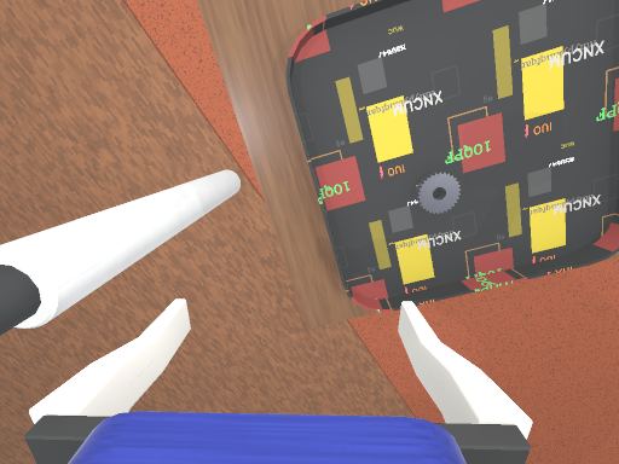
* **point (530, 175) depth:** 255 millimetres
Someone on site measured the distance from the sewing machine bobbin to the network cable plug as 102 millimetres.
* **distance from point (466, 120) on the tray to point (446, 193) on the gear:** 63 millimetres
